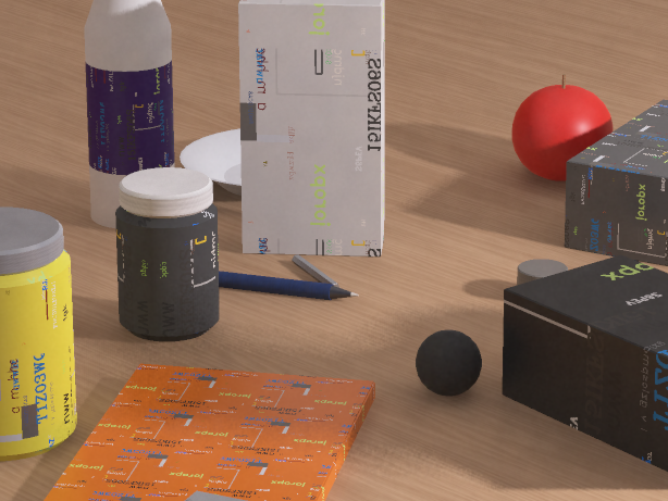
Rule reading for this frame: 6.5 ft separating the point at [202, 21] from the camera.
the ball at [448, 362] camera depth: 4.4 ft
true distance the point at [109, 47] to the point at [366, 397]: 1 ft
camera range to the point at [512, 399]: 4.4 ft
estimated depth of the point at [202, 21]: 6.5 ft
